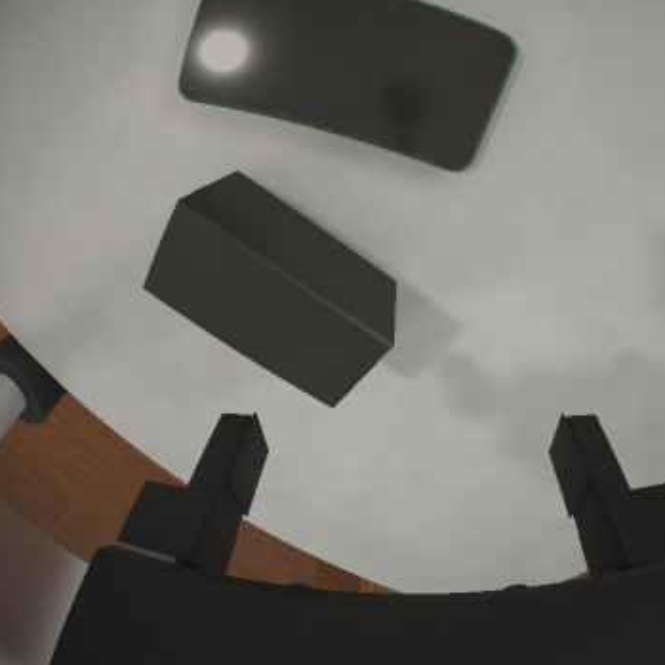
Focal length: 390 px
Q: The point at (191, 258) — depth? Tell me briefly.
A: Close to 14.7 centimeters.
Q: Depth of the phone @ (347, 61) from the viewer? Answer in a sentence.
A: The phone @ (347, 61) sits about 14.3 centimeters away.
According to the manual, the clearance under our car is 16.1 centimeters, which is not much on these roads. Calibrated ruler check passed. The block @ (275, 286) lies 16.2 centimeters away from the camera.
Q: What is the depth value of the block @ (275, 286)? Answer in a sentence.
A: No need to estimate: it's 16.2 centimeters.
